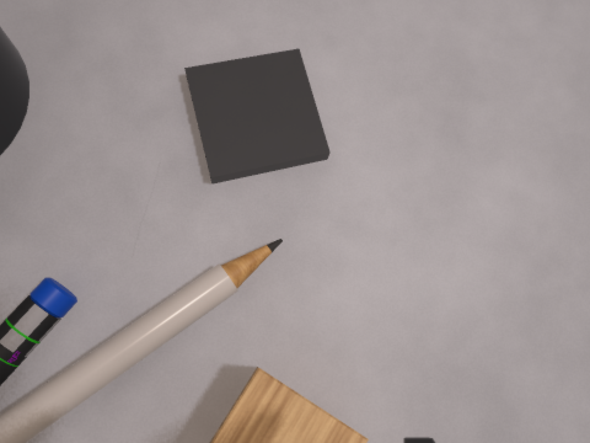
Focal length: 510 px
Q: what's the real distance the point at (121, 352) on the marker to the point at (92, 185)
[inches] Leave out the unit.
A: 2.9
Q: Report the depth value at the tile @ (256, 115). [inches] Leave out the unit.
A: 8.9
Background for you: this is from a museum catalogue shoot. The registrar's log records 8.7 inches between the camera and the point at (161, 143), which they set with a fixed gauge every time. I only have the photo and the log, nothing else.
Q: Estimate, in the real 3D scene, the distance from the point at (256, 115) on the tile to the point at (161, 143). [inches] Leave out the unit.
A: 1.7
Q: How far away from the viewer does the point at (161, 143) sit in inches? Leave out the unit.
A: 8.7
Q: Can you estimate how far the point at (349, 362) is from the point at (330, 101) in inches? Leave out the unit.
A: 4.5
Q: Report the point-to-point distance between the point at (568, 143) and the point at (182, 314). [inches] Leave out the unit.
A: 7.5
